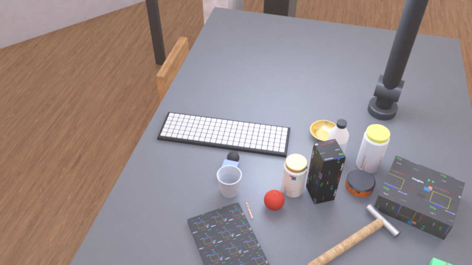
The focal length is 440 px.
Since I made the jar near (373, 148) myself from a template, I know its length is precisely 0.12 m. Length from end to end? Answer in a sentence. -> The span of the jar near (373, 148) along its longest direction is 0.12 m.
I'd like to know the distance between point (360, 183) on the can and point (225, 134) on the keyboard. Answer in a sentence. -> The distance from point (360, 183) on the can to point (225, 134) on the keyboard is 0.36 m.
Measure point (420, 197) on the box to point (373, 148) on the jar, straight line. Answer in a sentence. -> Between point (420, 197) on the box and point (373, 148) on the jar, the distance is 0.15 m.
